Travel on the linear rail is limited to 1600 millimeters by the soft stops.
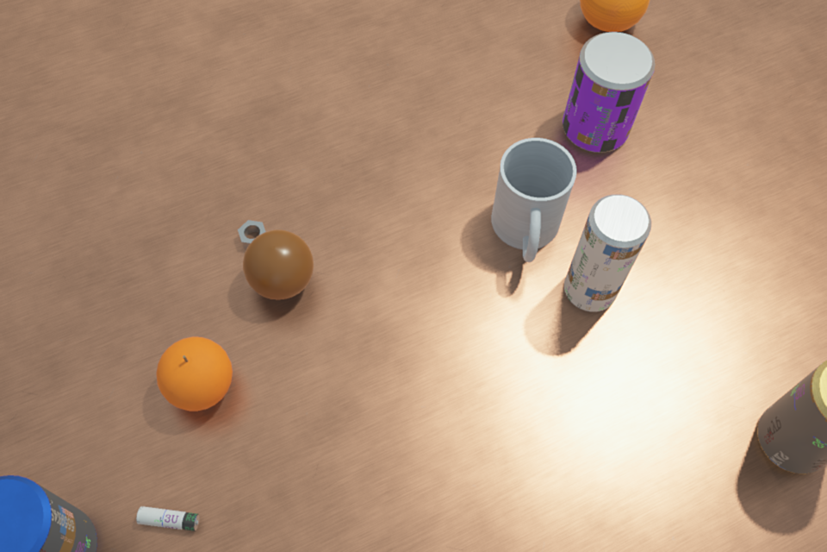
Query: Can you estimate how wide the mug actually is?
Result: 67 millimeters or so.
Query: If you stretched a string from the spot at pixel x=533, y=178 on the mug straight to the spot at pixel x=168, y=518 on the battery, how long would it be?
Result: Roughly 472 millimeters.
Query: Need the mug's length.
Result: It's 111 millimeters long.
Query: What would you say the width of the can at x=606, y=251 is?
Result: 51 millimeters
